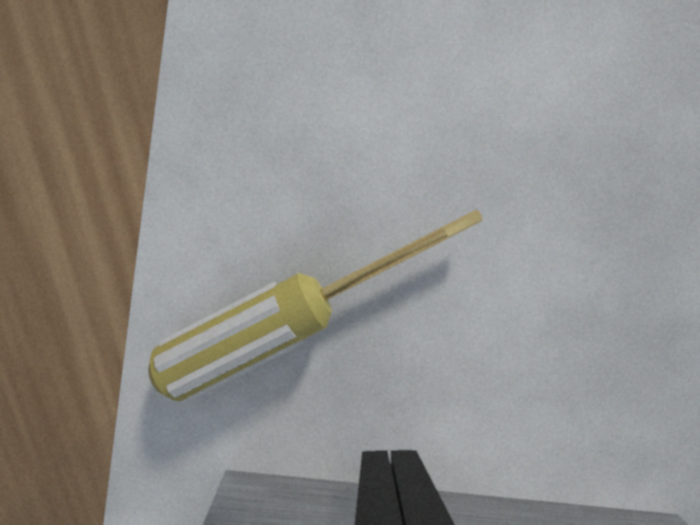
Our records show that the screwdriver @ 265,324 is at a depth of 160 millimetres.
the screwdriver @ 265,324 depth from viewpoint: 160 millimetres
